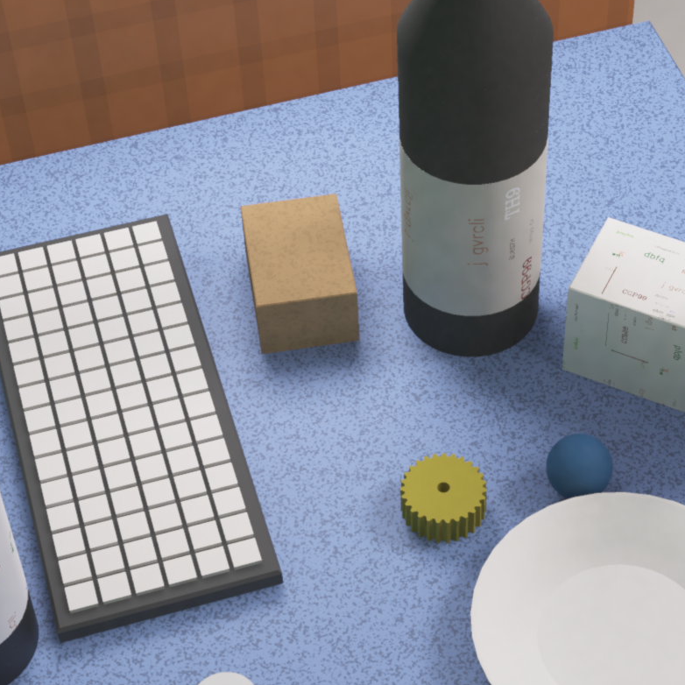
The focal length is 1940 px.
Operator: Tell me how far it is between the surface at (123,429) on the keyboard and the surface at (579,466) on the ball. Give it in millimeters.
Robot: 278mm.
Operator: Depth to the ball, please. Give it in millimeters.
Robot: 1132mm.
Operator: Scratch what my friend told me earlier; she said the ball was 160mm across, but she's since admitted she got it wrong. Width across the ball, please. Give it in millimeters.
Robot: 39mm.
